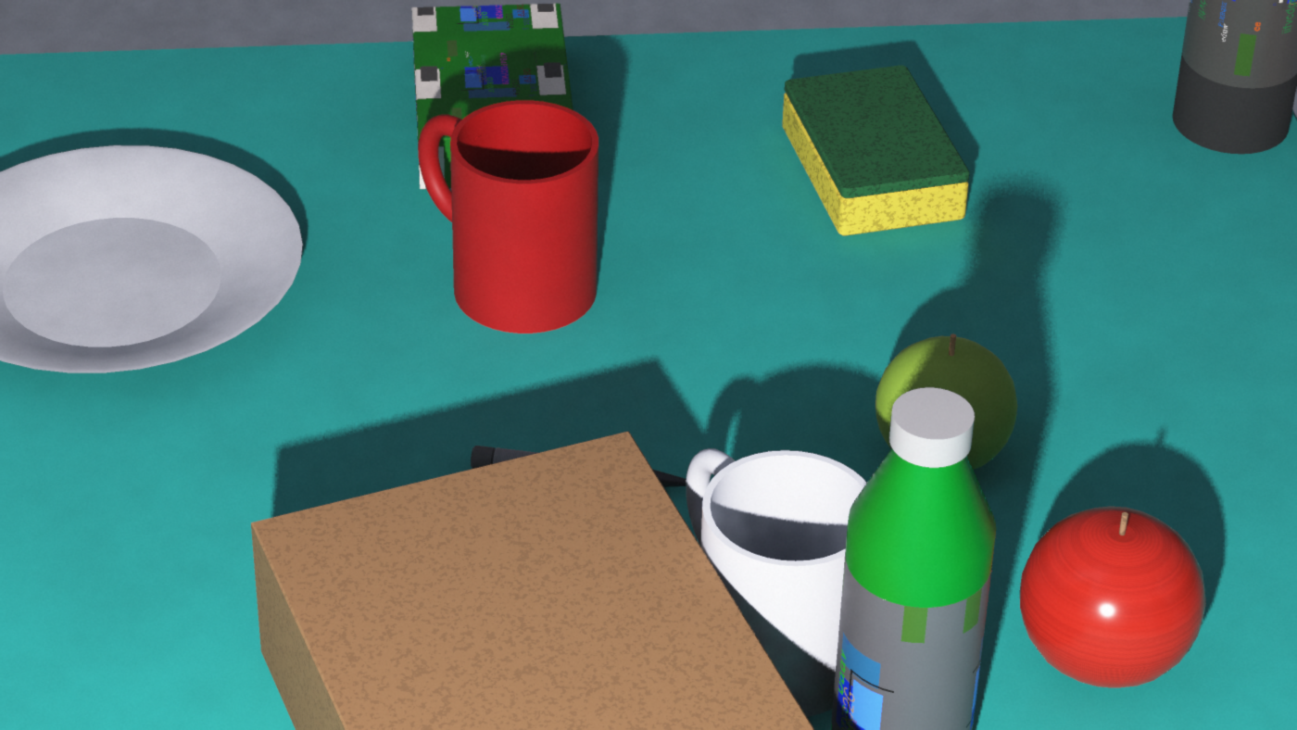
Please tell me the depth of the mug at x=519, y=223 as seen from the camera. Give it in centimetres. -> Roughly 139.3 centimetres.
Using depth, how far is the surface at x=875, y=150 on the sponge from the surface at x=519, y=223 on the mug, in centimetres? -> They're about 20.8 centimetres apart.
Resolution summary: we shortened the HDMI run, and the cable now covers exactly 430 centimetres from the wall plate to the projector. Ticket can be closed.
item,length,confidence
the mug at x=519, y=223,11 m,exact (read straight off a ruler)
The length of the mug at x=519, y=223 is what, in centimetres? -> 11 m can't be right. It looks like about 10.8 centimetres.
